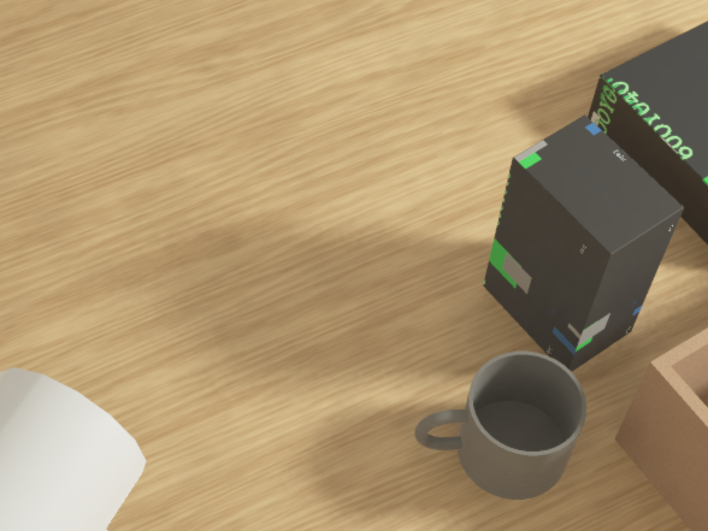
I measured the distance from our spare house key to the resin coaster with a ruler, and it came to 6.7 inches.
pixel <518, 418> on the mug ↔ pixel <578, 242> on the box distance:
6.4 inches
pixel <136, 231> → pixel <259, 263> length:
4.3 inches
